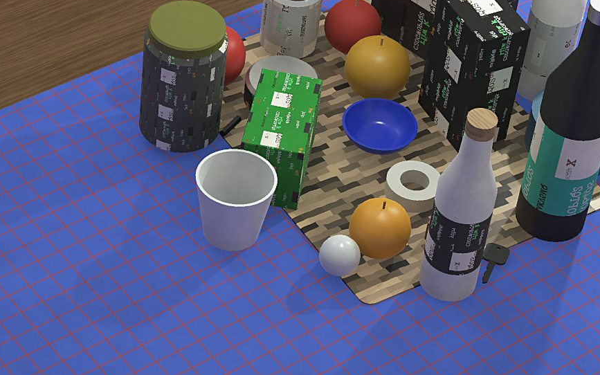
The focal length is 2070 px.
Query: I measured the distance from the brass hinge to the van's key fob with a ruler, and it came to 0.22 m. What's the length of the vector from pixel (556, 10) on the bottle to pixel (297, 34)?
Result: About 0.29 m, straight-line.
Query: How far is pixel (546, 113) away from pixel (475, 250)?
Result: ~0.16 m
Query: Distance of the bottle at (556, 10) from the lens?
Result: Roughly 2.28 m.
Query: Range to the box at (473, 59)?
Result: Roughly 2.21 m from the viewpoint.
